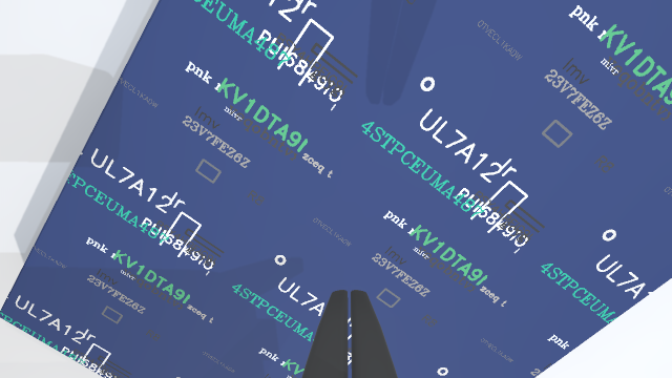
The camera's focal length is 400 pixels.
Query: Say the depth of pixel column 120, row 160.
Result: 12.4 centimetres
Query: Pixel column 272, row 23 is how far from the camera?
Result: 10.6 centimetres
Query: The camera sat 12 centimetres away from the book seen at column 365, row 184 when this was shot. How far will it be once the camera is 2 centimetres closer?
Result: 10 centimetres
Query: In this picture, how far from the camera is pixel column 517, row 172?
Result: 11.5 centimetres
